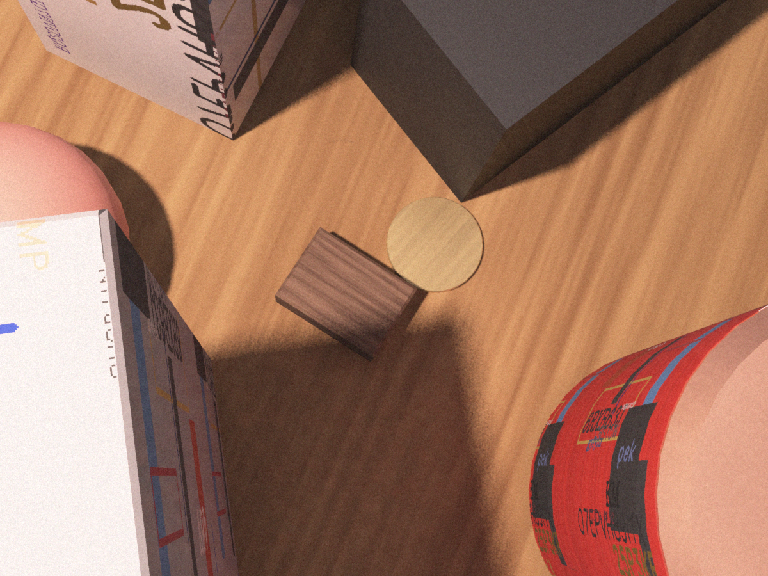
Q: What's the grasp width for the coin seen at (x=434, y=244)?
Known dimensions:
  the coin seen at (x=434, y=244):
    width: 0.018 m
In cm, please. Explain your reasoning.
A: Physical size ~ 1.8 cm, as given
So the width is 1.8 cm.
